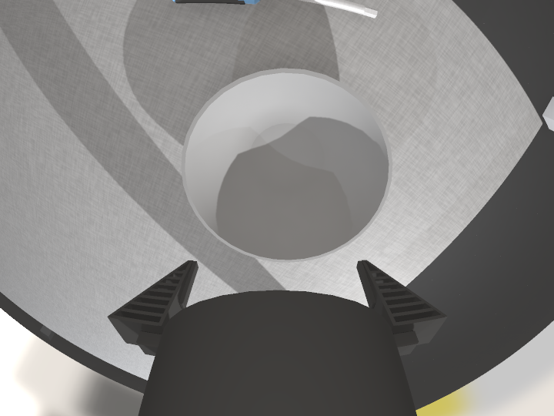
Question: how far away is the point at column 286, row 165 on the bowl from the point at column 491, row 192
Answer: Around 23.4 centimetres

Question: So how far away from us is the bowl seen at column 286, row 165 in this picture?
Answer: Around 22.1 centimetres

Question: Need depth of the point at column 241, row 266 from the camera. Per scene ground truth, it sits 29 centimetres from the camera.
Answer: 29 centimetres

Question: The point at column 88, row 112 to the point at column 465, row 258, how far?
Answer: Around 176.6 centimetres

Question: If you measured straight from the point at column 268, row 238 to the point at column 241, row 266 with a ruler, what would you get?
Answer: Around 7.8 centimetres

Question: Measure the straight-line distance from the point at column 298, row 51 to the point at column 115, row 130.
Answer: Around 17.8 centimetres

